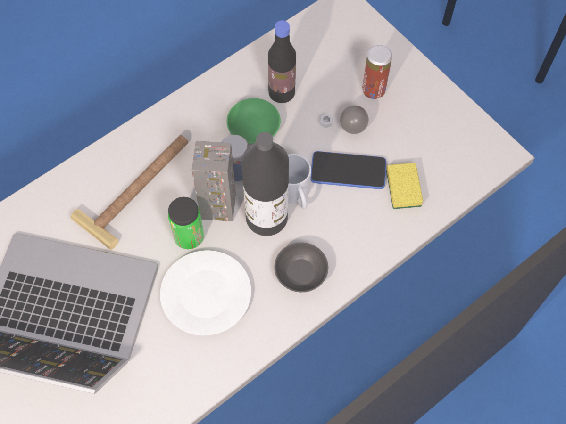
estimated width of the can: 0.05 m
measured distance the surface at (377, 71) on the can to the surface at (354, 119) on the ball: 0.11 m
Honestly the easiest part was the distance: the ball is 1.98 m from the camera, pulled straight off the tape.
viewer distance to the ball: 1.98 m
